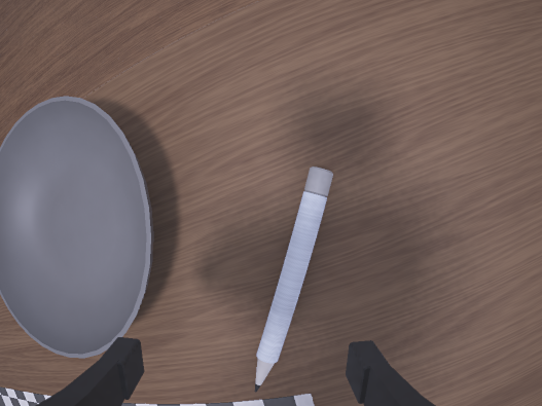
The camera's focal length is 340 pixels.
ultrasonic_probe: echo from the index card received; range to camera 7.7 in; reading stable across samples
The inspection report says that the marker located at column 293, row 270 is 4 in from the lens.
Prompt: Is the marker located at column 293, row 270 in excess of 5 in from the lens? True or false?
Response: false

